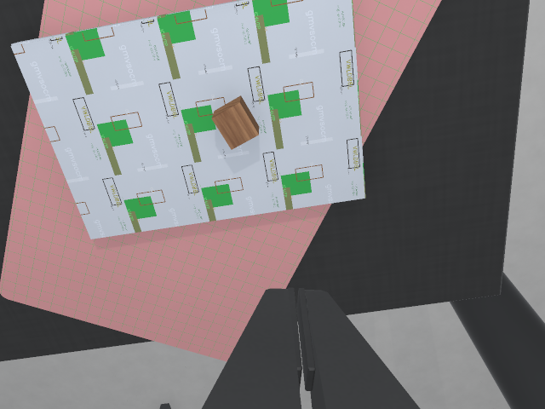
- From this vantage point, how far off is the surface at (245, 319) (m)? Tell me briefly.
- Roughly 0.372 m.
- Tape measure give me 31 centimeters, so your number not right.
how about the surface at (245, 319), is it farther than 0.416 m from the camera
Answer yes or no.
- no
